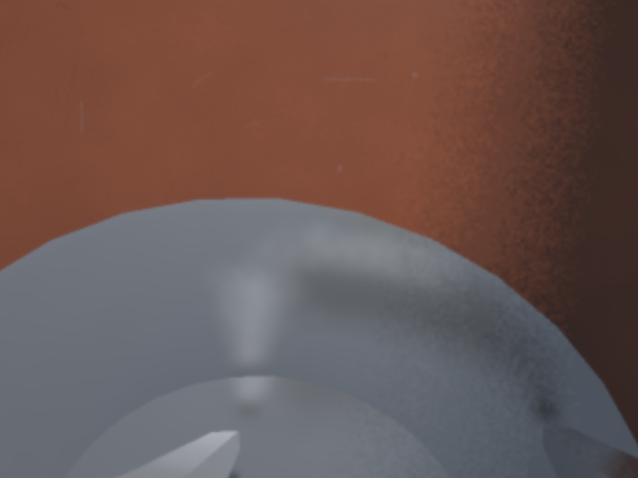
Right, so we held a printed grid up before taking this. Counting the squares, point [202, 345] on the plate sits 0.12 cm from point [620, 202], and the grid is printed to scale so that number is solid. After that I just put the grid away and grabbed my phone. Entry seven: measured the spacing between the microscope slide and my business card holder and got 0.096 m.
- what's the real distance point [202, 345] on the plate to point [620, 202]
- Roughly 0.12 m. The 0.12 cm figure must have the wrong number or unit.
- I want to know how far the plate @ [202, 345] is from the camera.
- It's 0.149 m away.
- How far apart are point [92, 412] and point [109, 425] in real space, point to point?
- My estimate is 0.006 m.
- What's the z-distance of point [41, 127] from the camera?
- Approximately 0.16 m.
